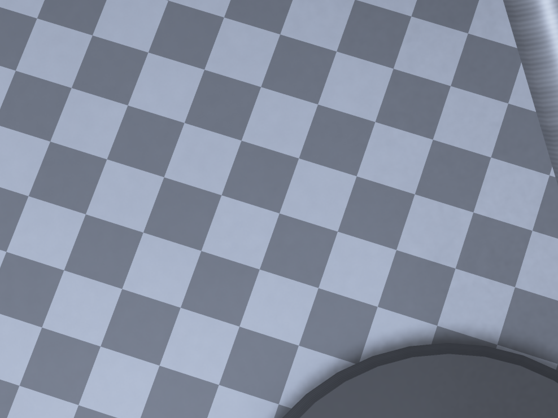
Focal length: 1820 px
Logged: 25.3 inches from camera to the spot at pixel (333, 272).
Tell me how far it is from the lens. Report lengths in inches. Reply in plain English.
25.3 inches.

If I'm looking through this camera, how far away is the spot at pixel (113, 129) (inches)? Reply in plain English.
That's 26 inches.

